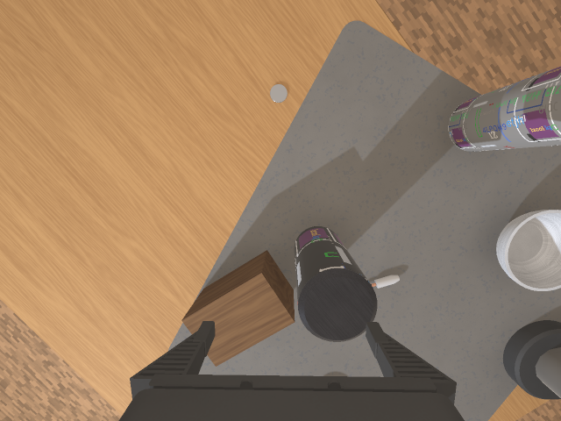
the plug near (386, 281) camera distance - 12 inches
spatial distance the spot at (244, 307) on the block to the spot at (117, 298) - 7.1 inches
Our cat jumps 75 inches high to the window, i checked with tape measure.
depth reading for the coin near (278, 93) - 11.1 inches
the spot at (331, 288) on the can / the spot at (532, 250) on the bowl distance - 10.8 inches
